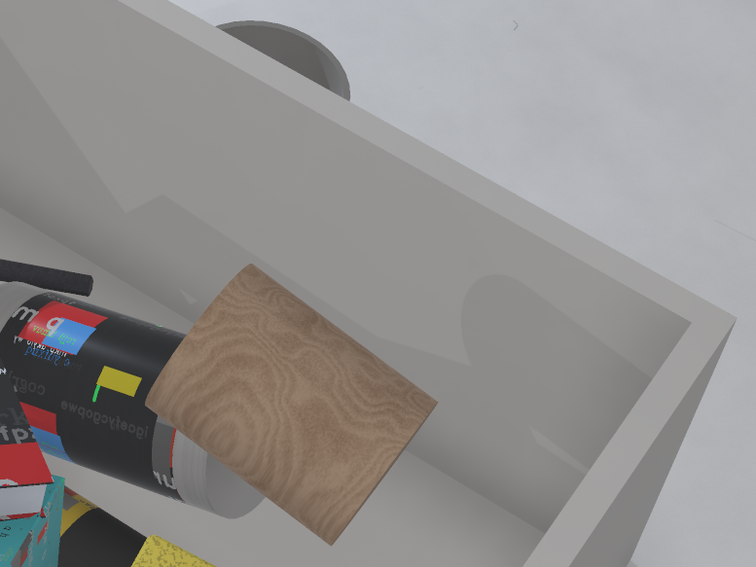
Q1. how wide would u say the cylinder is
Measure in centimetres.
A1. 8.2cm wide.

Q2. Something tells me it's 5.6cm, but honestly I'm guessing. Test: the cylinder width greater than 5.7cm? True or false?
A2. True.

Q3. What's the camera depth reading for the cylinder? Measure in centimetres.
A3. Somewhere near 81.9cm.

